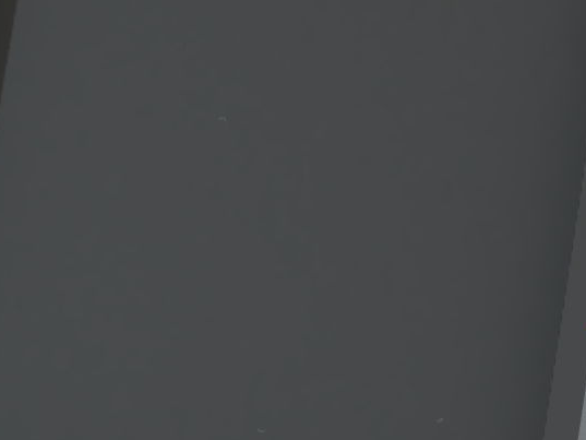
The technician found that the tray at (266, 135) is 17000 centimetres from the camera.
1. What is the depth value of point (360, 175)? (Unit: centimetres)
117.2 centimetres
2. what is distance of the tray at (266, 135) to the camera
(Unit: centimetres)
I think there's been a mix-up: it looks like 117.3 centimetres, not 17000 centimetres.
